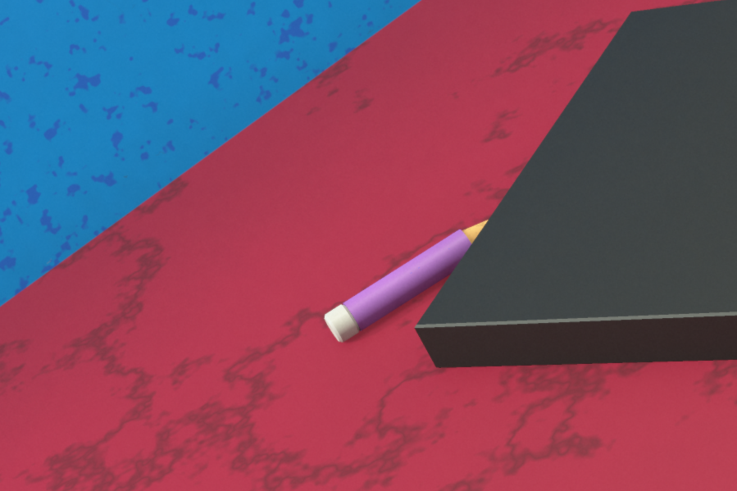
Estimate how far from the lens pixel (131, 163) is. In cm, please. 127.8
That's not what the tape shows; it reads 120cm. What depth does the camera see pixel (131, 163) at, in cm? 120
